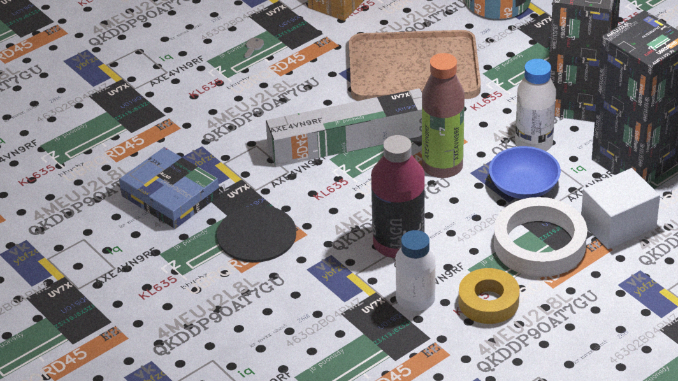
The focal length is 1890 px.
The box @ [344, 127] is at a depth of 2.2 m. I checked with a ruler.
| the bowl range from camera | 2.2 m |
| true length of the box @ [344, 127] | 0.18 m |
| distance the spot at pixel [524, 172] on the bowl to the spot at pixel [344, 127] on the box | 0.22 m |
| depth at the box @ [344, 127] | 2.2 m |
